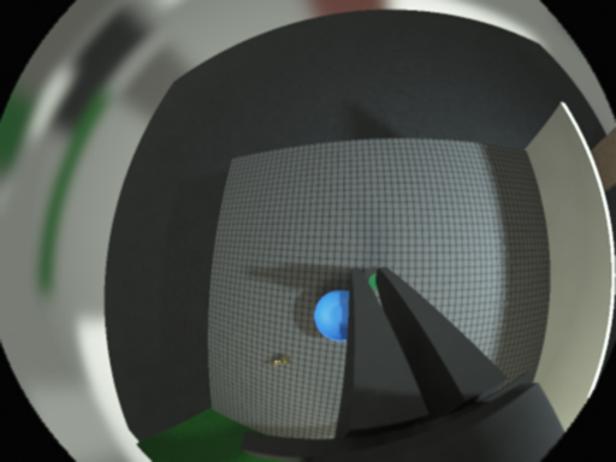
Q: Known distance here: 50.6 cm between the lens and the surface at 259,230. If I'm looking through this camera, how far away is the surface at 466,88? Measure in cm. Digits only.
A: 87.4
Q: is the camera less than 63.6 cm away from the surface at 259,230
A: yes
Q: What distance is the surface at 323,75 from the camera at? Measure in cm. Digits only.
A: 126.6
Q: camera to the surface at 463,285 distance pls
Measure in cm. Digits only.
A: 32.6
